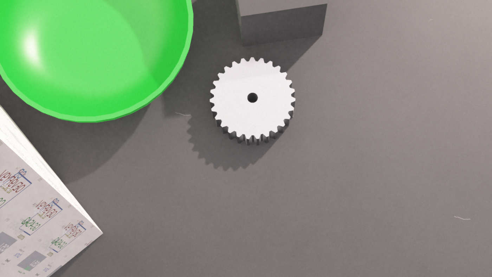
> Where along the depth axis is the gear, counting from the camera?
Around 58.2 cm
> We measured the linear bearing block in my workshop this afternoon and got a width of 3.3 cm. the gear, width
Around 5.3 cm
